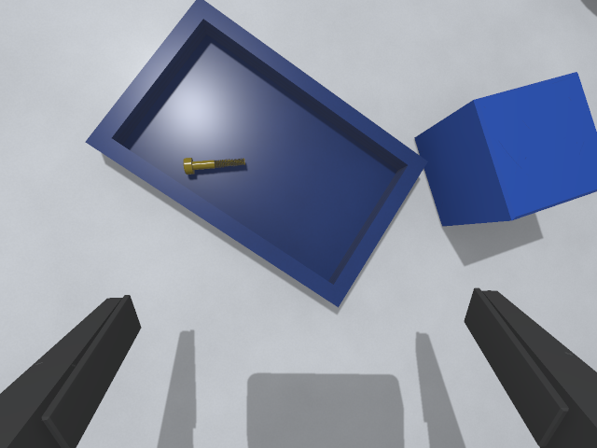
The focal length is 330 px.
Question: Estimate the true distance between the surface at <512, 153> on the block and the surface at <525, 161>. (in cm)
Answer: 0.6

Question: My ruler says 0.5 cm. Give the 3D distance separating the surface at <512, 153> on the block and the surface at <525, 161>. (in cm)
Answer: 0.5

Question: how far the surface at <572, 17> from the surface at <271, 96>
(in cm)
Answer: 14.7

